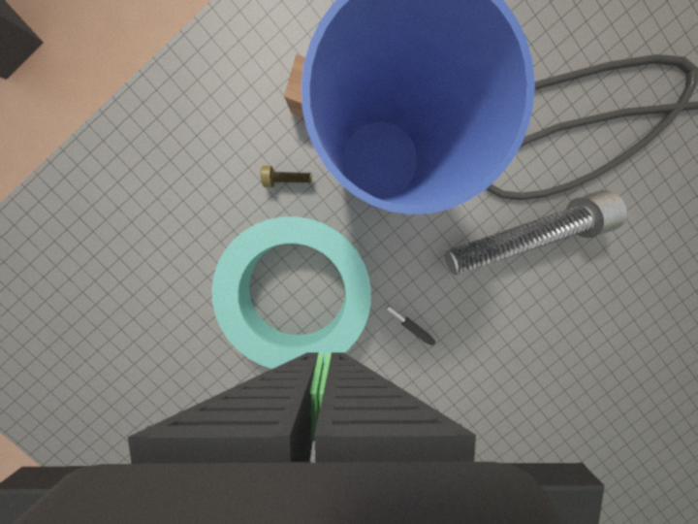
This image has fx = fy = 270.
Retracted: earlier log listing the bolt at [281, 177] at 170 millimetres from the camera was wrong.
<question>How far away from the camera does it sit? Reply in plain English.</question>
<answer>The depth is 192 millimetres.</answer>
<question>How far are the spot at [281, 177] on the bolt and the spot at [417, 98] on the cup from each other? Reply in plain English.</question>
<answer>Straight line: 101 millimetres.</answer>
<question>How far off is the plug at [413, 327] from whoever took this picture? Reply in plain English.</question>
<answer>213 millimetres.</answer>
